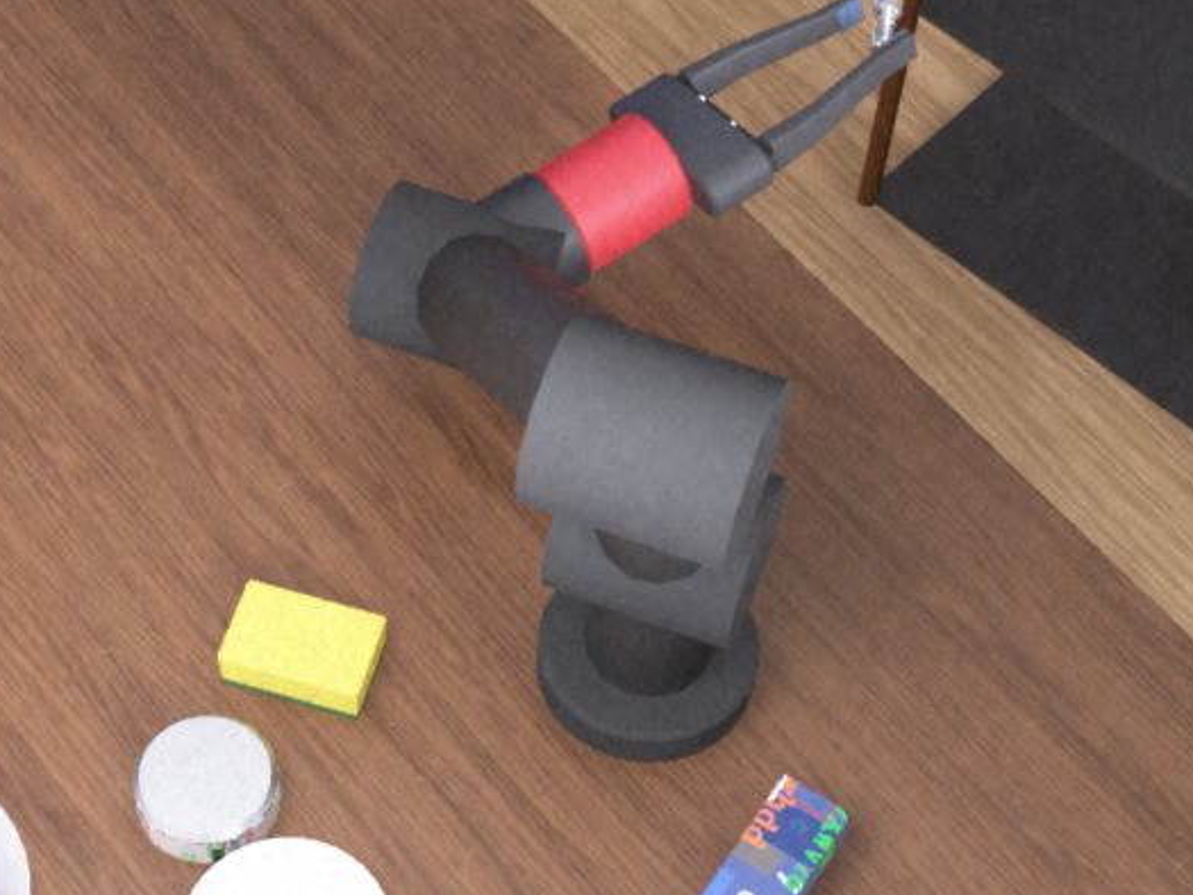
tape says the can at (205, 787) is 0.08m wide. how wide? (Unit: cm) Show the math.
Physical span ≈ 8.0 cm (your figure)
There's nothing to calculate: the width is 8.0 cm.
